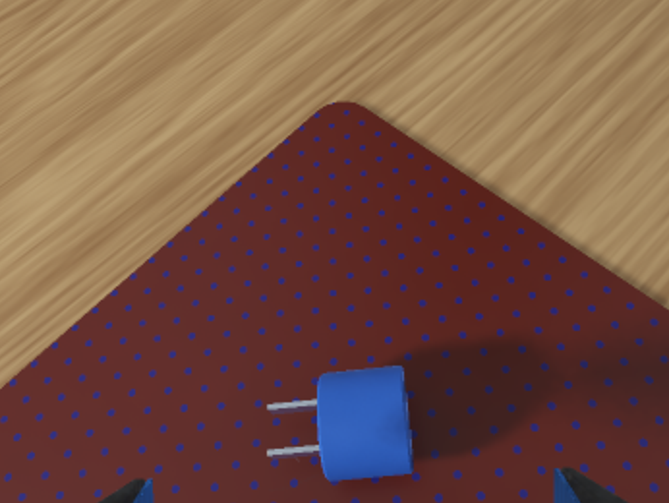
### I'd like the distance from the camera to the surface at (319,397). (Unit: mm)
Approximately 173 mm.

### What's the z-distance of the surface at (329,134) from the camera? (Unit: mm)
The surface at (329,134) sits about 248 mm away.

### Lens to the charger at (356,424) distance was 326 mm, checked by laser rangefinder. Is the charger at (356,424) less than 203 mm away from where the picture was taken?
nope

